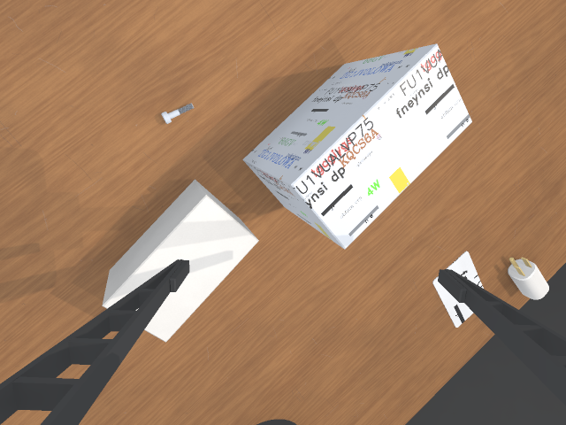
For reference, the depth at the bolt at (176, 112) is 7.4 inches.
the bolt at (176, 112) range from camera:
7.4 inches
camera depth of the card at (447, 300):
12.5 inches
